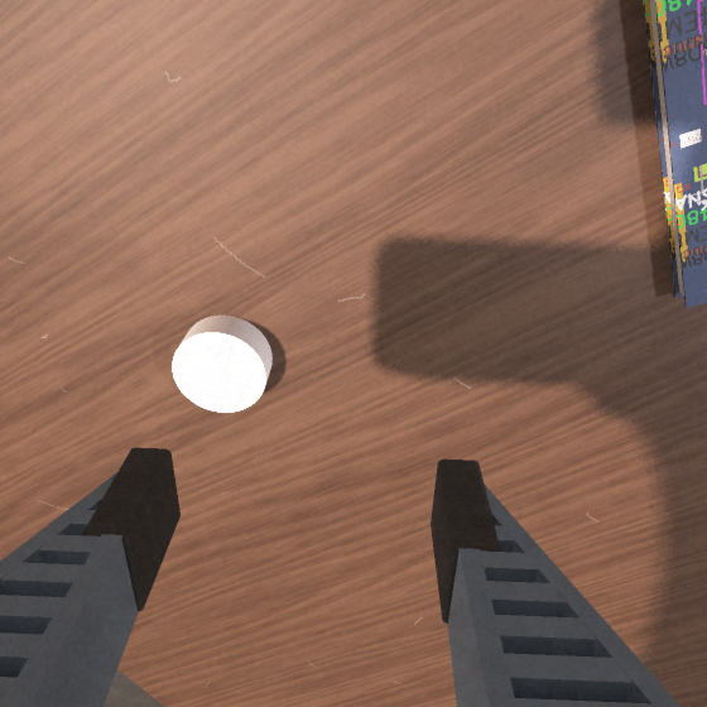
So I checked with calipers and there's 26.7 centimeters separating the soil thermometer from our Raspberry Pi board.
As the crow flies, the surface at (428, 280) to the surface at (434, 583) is 17.4 centimeters.
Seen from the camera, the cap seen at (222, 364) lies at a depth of 23.3 centimeters.
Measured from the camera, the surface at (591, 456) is 26.5 centimeters away.
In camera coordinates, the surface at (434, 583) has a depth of 31.3 centimeters.
